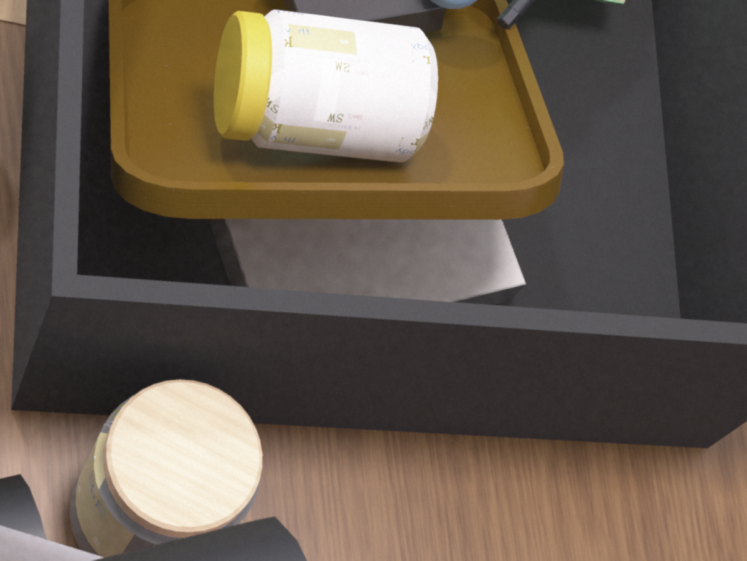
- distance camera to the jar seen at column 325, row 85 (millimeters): 980
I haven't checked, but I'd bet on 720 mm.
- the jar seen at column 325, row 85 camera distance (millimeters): 980
